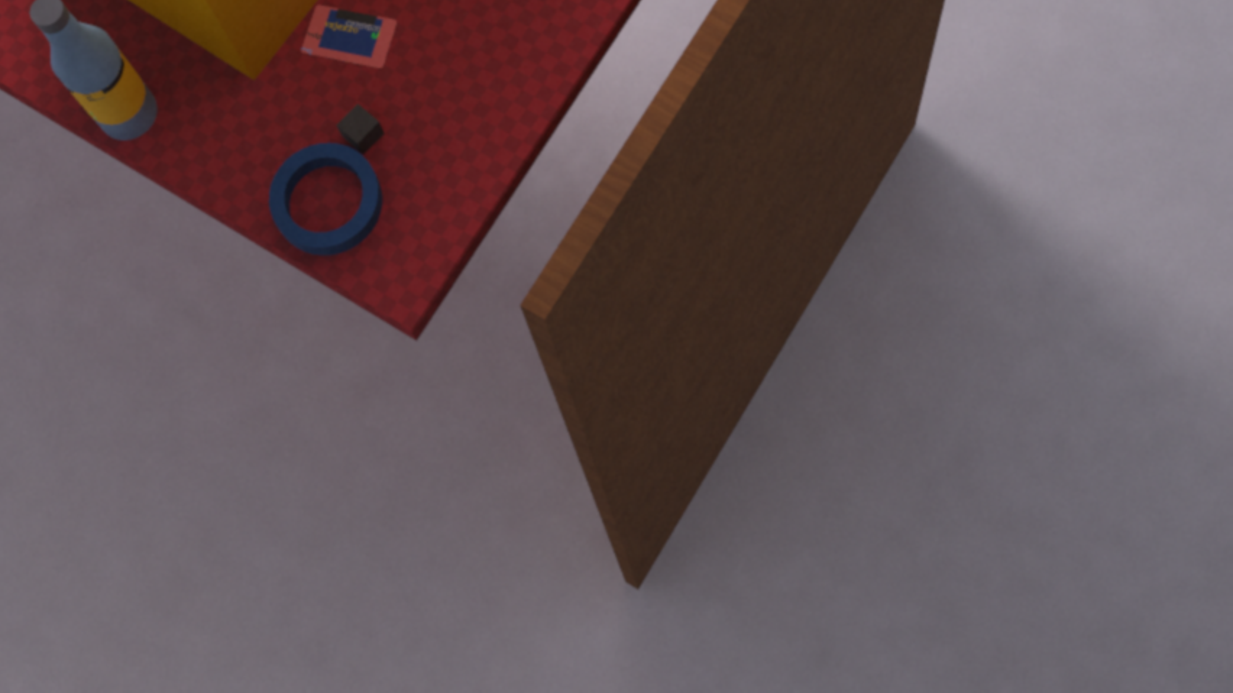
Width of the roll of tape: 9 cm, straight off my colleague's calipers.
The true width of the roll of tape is 9 cm.
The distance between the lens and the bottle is 144 cm.
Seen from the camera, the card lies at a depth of 156 cm.
